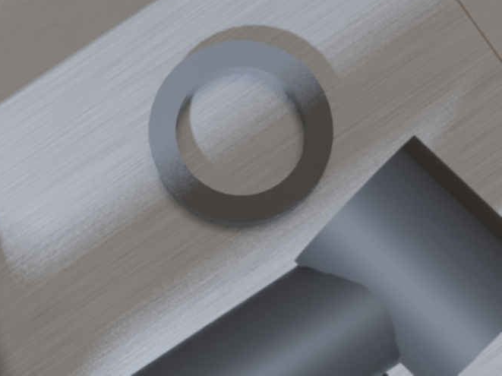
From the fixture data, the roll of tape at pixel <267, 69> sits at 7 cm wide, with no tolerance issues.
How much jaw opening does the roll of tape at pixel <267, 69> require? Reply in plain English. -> You said it's 7 cm.
